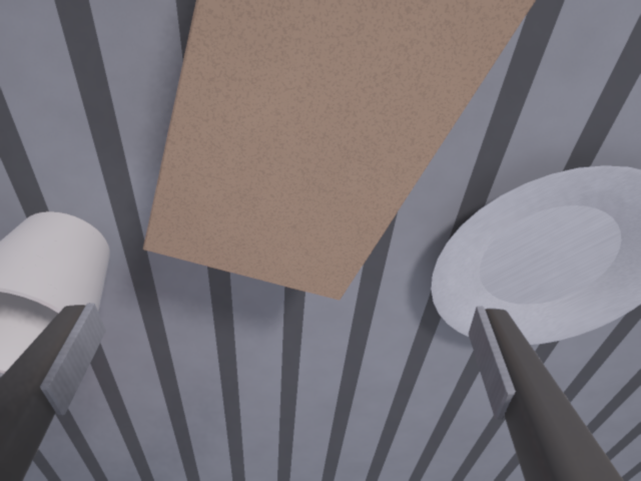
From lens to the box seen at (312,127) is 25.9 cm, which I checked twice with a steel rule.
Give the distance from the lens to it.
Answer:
25.9 cm
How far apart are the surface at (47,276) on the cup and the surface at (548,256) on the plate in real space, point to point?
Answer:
About 42.8 cm
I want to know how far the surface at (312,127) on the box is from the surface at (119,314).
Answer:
About 33.8 cm
